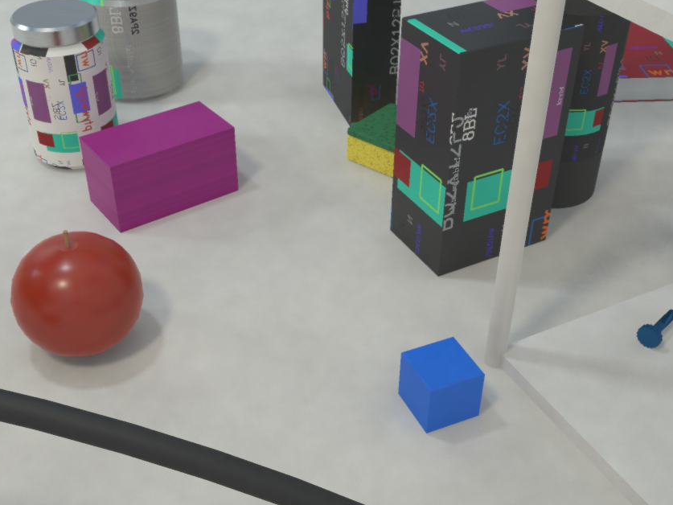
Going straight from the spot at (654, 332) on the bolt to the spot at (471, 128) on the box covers 16.2 cm.
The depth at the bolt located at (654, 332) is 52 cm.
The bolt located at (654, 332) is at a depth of 52 cm.
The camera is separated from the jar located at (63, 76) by 65.4 cm.
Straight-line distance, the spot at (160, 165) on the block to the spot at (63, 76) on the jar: 10.7 cm.
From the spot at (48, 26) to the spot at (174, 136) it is 12 cm.
